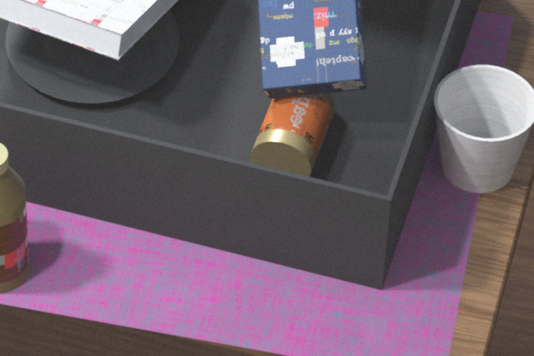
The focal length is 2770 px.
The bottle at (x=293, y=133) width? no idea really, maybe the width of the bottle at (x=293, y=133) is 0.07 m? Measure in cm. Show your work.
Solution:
Distance from the camera ≈ 248.0 cm
Endpoints: (265, 118), (323, 139)
Size in the image = sqrt((323 - 265)^2 + (139 - 118)^2) = 62 px
Actual size = distance from the camera * size in the image / focal length = 248.0 * 62 / 2770 = 5.6 cm
